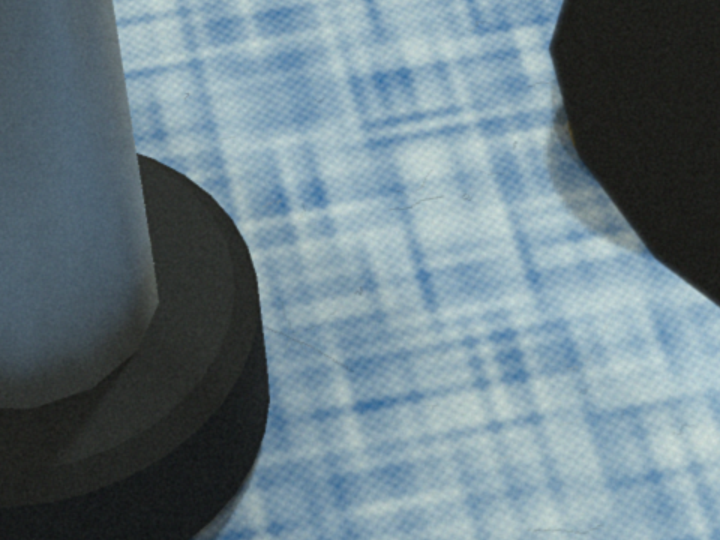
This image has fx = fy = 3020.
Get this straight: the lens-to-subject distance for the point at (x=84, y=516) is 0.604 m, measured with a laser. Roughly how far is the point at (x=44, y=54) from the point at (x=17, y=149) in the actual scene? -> Approximately 0.022 m.
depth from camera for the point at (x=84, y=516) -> 0.604 m.
